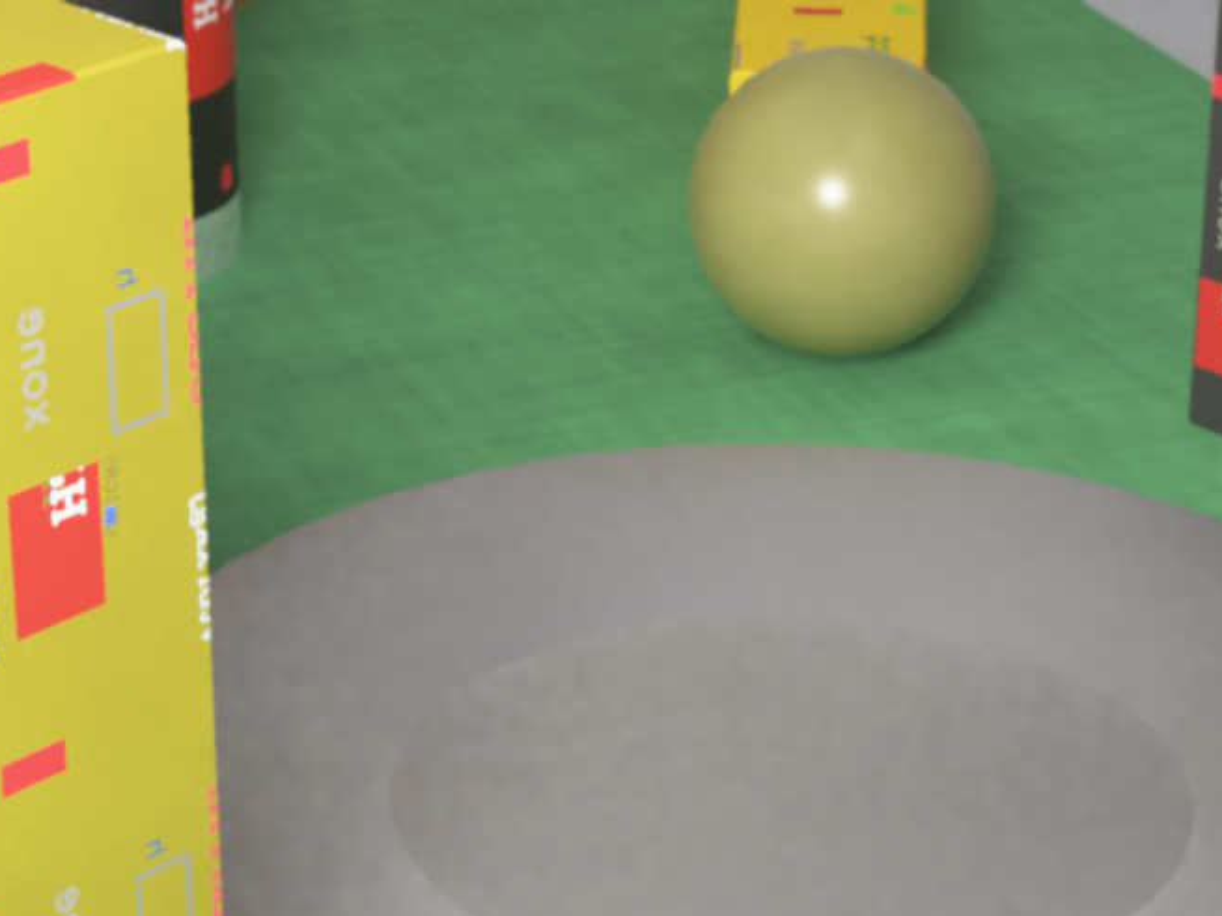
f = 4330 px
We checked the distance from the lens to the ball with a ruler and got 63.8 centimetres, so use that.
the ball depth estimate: 63.8 centimetres
